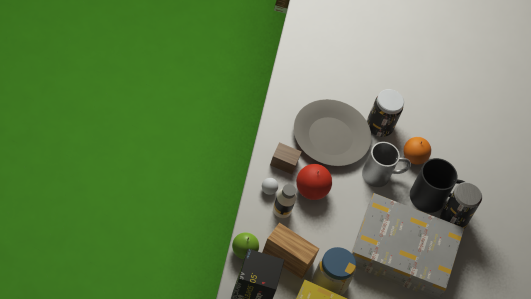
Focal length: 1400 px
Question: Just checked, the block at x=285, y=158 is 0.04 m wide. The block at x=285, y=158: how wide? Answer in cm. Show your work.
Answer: Actual size = 4.0 cm, as given
So the width is 4.0 cm.
